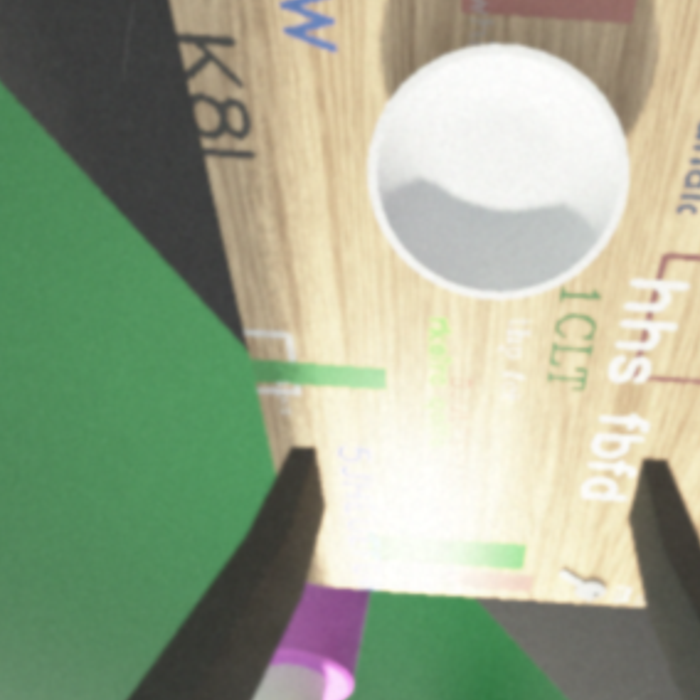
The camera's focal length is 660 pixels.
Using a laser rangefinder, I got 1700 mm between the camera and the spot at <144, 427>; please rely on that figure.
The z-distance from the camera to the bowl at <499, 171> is 257 mm.
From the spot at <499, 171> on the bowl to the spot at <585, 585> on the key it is 284 mm.
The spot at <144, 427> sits 1700 mm from the camera.
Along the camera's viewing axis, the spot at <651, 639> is 433 mm out.
